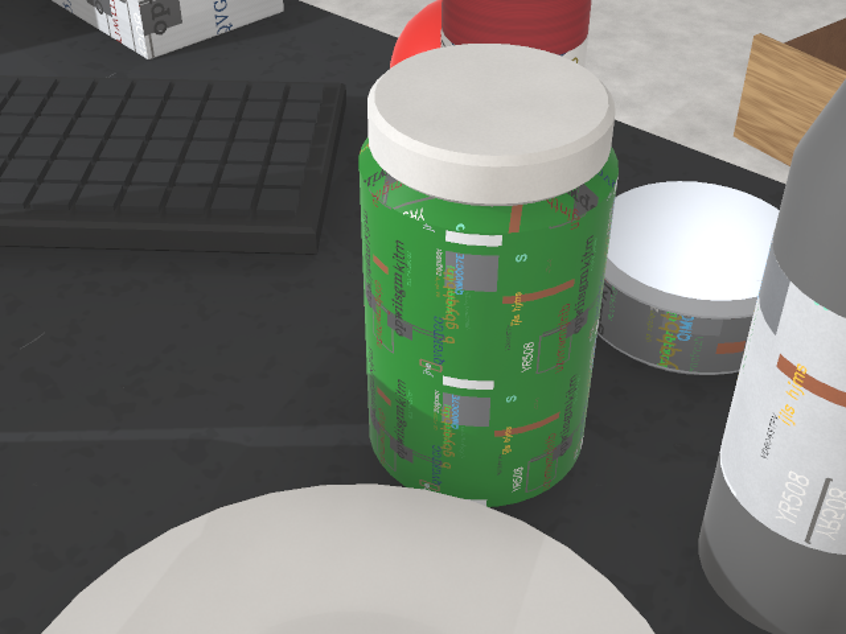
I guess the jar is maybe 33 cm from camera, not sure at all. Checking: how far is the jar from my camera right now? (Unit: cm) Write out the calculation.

Real size ≈ 6.9 cm
Opposite edges: (362, 257), (602, 289)
Apparent size = √((602 − 362)² + (289 − 257)²) = 242 px
Focal length ≈ 1110 px
Distance from the camera = focal length × real size / apparent size = 1110 × 6.9 / 242 = 31.6 cm
